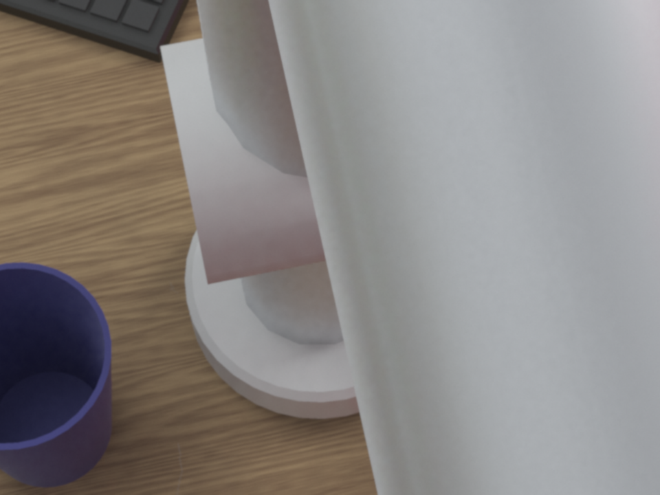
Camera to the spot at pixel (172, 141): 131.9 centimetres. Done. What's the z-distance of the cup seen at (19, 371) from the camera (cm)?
123 centimeters
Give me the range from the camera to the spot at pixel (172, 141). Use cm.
131.9 centimeters
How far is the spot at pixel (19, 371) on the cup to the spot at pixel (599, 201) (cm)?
91.2 centimeters
